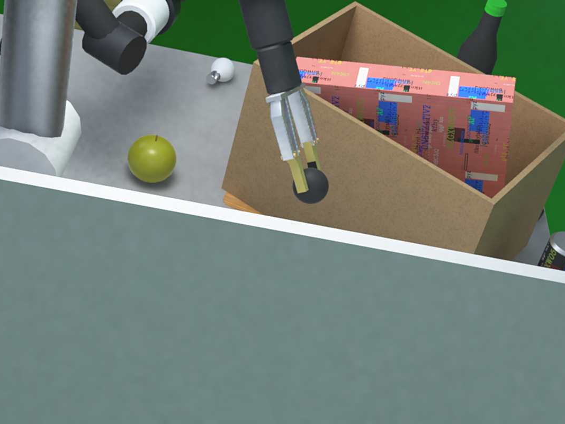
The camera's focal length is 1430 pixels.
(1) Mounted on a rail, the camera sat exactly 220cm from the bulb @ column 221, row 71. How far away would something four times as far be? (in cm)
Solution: 880 cm.
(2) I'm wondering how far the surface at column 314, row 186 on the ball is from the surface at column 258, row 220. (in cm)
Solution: Approximately 19 cm.
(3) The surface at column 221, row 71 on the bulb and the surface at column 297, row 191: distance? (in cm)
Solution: Approximately 61 cm.
